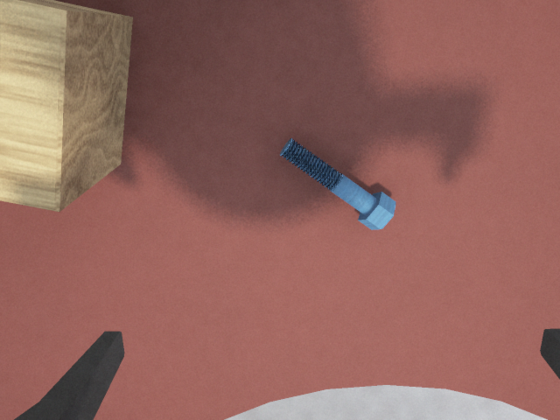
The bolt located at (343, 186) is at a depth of 0.17 m.
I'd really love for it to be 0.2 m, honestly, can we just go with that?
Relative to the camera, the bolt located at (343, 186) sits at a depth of 0.17 m.
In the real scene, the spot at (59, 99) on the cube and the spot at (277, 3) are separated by 0.08 m, point to point.
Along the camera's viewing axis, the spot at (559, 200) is 0.18 m out.
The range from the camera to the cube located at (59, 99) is 0.12 m.
